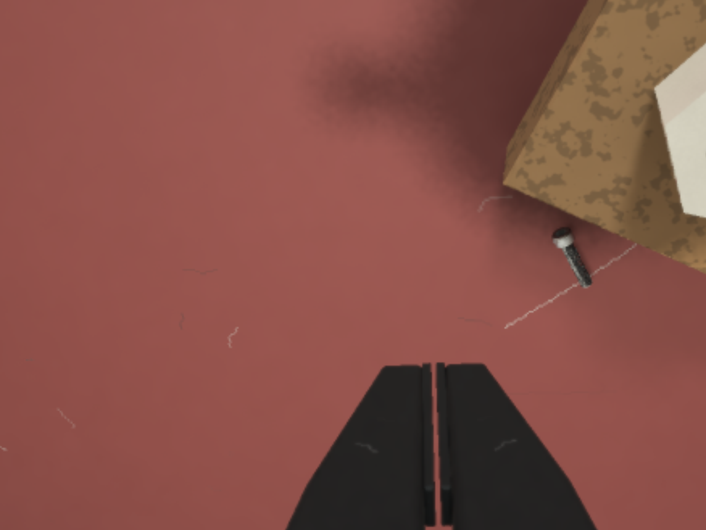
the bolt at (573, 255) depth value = 220 millimeters
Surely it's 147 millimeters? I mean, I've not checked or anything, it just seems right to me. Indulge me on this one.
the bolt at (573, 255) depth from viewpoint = 220 millimeters
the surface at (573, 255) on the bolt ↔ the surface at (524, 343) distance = 43 millimeters
